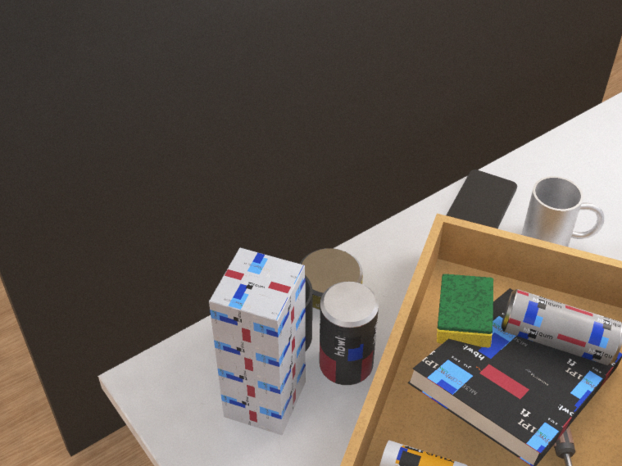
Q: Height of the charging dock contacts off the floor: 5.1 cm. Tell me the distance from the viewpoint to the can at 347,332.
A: 98.5 cm
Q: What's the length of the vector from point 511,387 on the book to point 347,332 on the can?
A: 19.1 cm
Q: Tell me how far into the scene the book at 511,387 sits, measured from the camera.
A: 97.2 cm
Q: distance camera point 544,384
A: 98.8 cm
